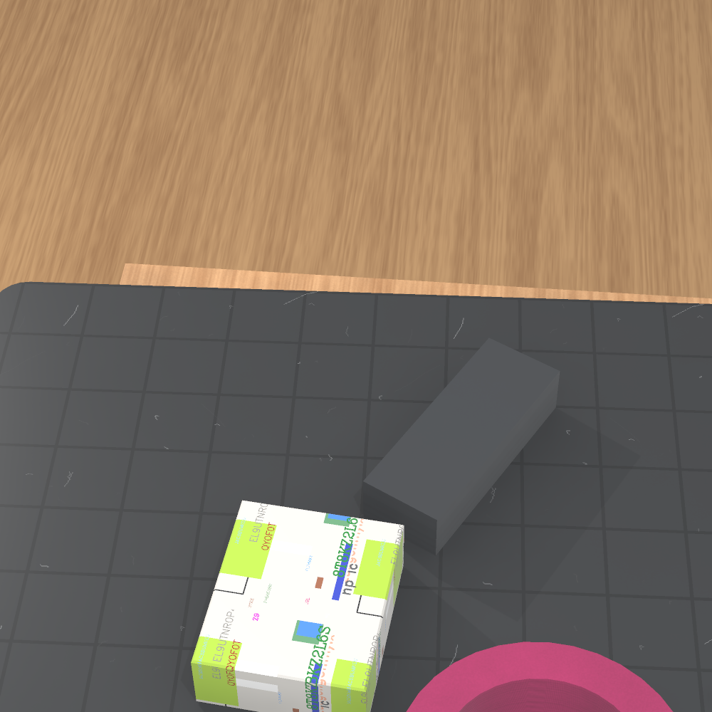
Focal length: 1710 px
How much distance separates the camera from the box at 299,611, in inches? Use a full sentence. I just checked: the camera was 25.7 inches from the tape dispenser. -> The z-distance from the camera to the box at 299,611 is 26.8 inches.
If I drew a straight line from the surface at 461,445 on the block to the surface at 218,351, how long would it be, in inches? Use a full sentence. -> The distance from the surface at 461,445 on the block to the surface at 218,351 is 5.5 inches.
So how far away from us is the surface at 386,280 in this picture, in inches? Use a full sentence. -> In camera coordinates, the surface at 386,280 has a depth of 33.6 inches.
